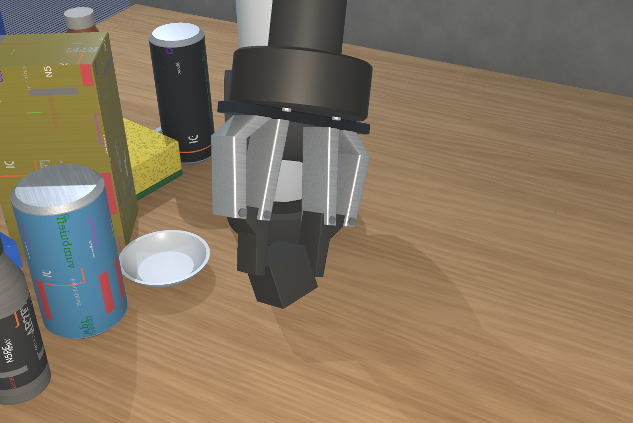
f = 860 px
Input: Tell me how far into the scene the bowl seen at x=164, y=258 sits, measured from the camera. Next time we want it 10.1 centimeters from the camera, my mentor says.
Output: 74 centimeters.
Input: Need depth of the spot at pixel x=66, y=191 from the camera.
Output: 61.2 centimeters.
